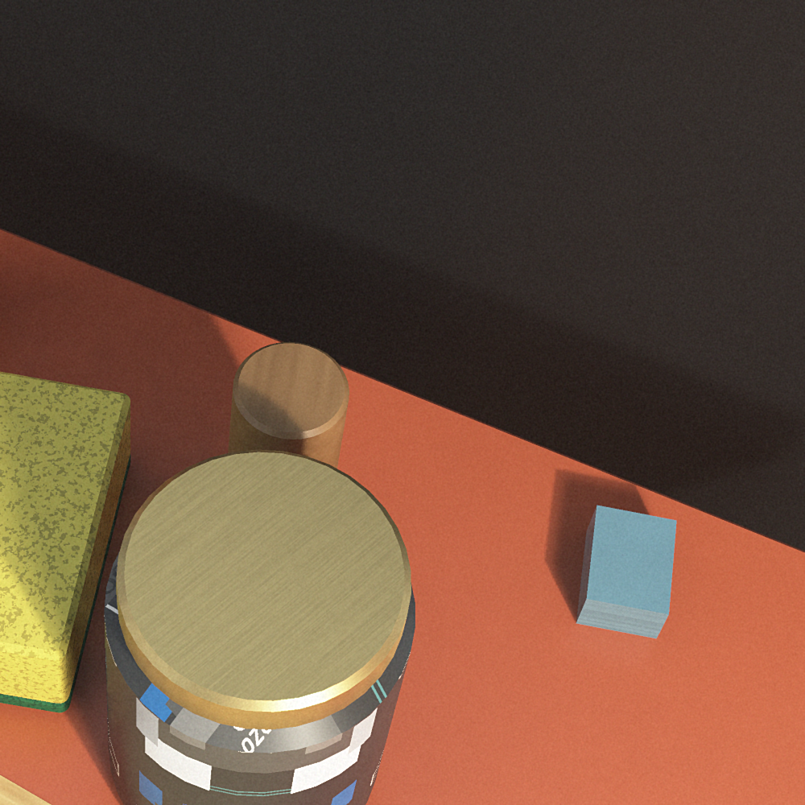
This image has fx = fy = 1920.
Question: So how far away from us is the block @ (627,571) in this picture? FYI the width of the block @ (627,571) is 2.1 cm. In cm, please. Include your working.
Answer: True size ~ 2.1 cm (from the question)
Edge pixels: (583, 567), (672, 577)
Apparent size = sqrt((672 - 583)**2 + (577 - 567)**2) = 90 px
Distance from the camera = focal length * true size / apparent size = 1920 * 2.1 / 90 = 44.8 cm
